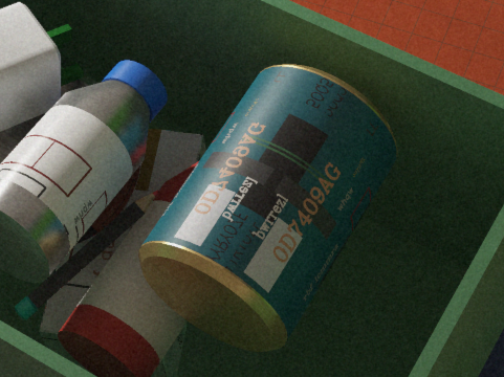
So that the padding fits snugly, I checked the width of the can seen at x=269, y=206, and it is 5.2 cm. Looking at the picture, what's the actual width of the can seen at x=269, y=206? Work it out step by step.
Physical span ~ 5.2 cm (your figure)
No estimate is needed, so the answer is 5.2 cm.
